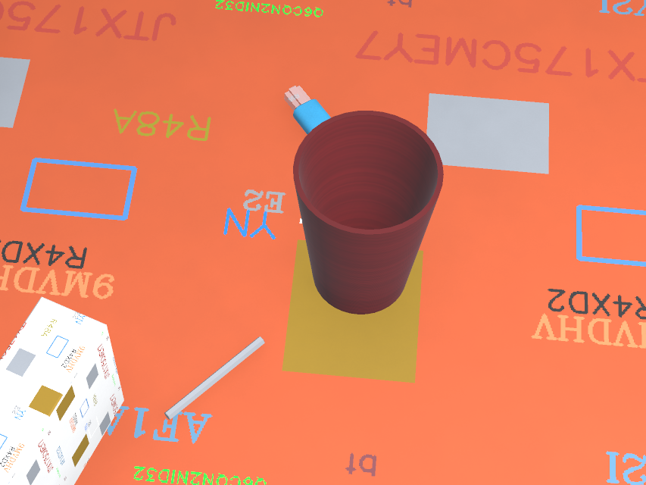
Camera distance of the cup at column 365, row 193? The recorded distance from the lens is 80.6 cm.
80.6 cm
